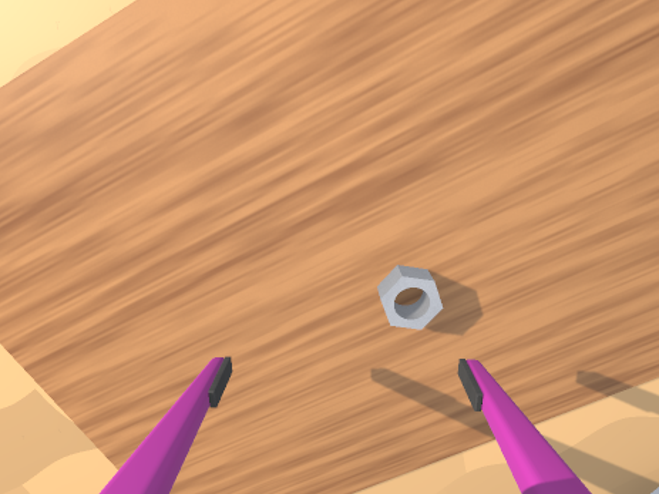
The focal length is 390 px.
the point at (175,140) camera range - 16.6 cm
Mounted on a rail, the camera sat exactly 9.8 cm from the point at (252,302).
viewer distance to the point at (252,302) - 9.8 cm
